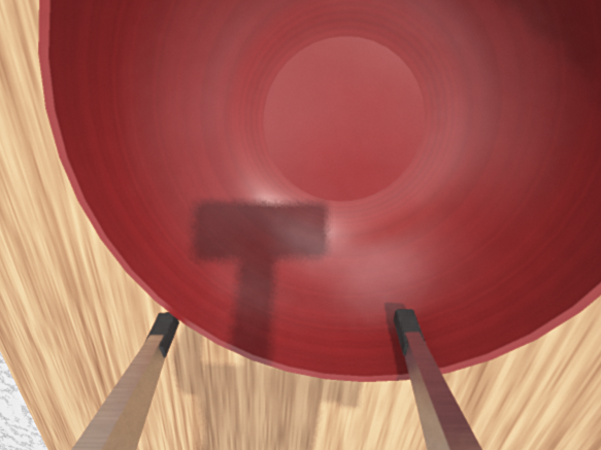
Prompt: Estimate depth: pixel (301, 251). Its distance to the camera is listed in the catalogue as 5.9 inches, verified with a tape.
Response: Depth: 5.9 inches.

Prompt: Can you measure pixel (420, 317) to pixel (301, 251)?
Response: 2.3 inches

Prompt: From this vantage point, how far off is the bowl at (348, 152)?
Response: 5.4 inches.

